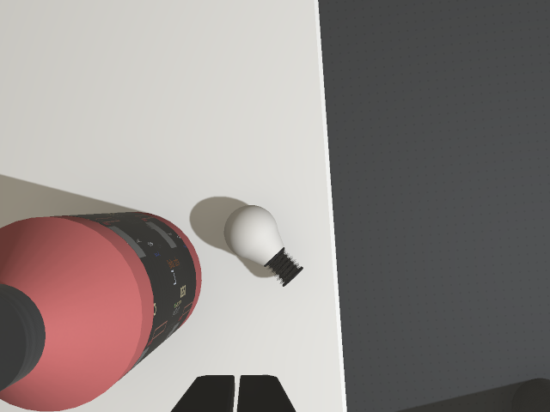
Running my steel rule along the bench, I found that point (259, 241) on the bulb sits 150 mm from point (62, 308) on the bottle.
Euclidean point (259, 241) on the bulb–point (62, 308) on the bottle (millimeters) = 150
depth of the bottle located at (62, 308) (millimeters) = 253
